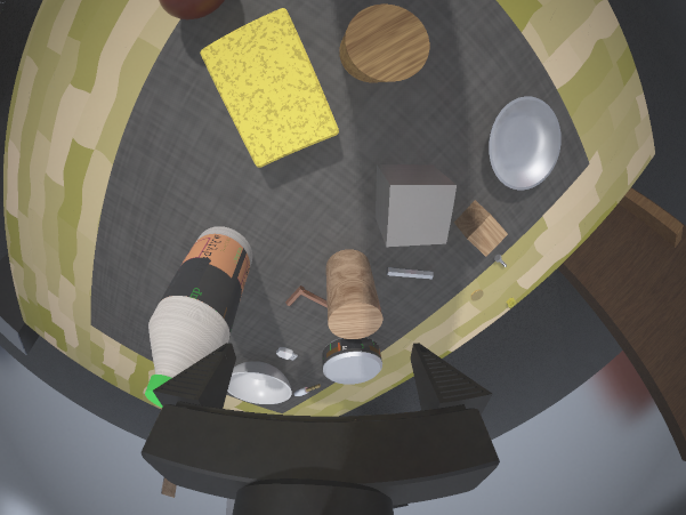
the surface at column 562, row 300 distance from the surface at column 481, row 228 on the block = 173.5 cm.
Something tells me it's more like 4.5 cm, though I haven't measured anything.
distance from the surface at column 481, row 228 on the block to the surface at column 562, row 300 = 173.5 cm.
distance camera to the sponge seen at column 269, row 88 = 17.3 cm.
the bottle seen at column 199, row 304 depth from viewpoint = 17.9 cm.
